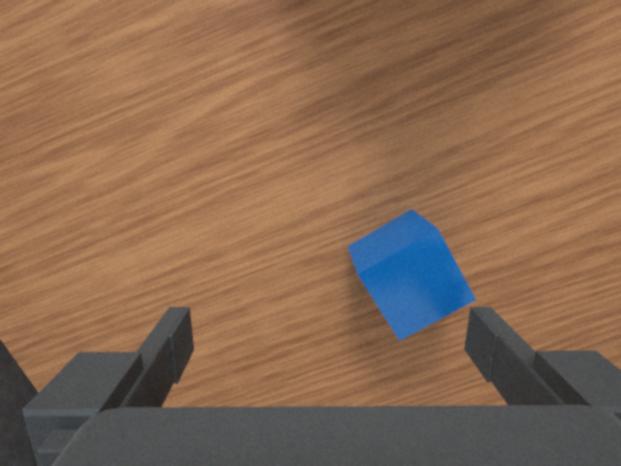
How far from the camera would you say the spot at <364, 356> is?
203 millimetres
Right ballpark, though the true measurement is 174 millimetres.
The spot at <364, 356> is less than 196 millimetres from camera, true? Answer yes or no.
yes
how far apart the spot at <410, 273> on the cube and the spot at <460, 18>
96 millimetres
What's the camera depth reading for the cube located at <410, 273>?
128 millimetres
